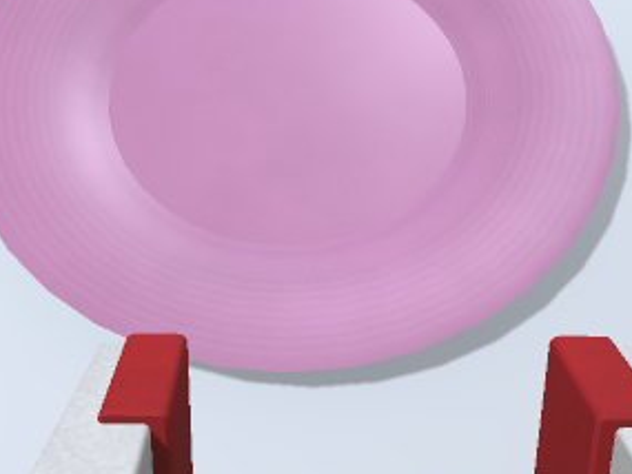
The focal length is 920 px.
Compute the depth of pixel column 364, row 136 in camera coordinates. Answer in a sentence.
It's about 25.9 cm away.
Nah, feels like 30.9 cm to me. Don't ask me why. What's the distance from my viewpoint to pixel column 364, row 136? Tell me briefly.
Maybe 25.9 cm.
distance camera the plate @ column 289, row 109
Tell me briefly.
Close to 26.3 cm.
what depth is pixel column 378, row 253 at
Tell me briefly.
Looks like 23.6 cm.
